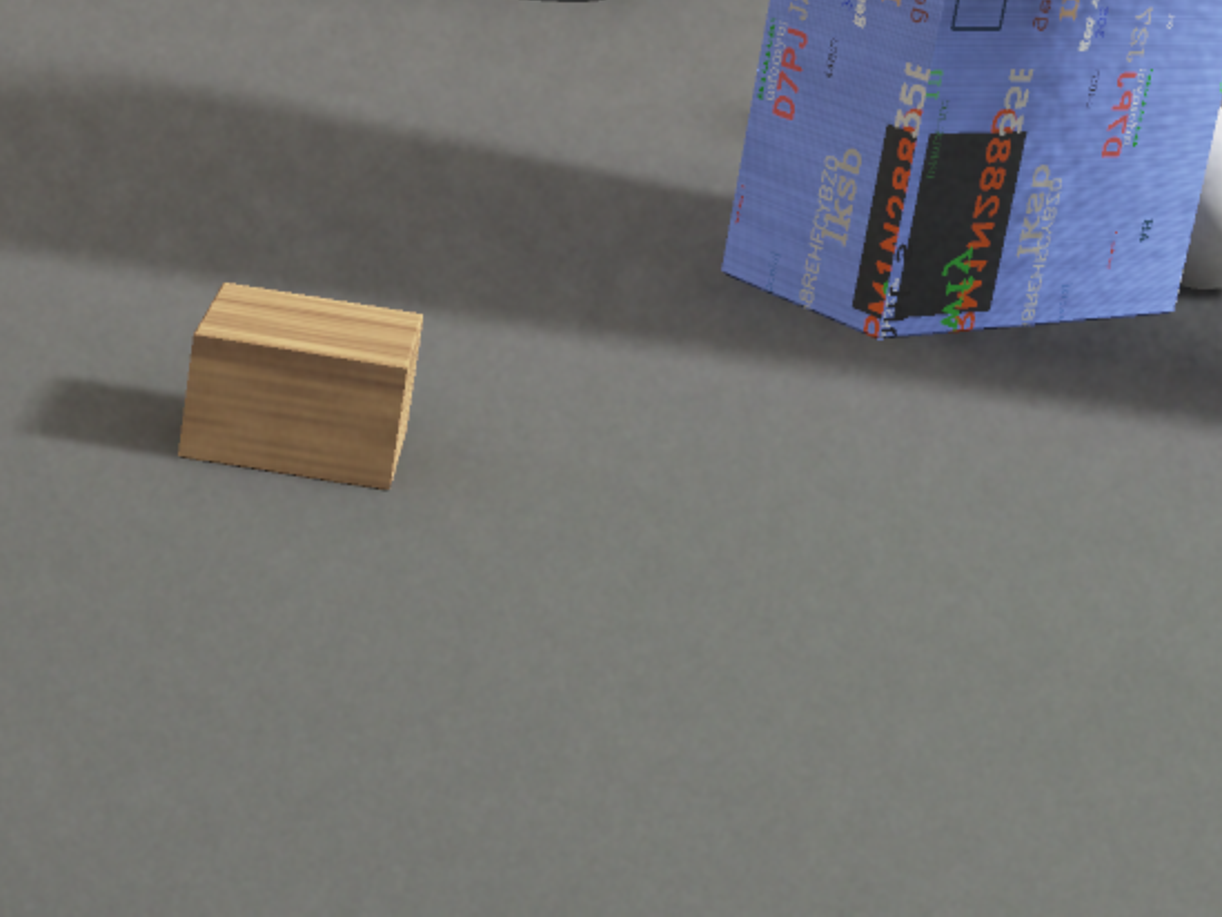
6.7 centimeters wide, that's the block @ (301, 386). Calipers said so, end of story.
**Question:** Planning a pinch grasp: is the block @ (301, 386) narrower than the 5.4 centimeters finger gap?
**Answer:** no

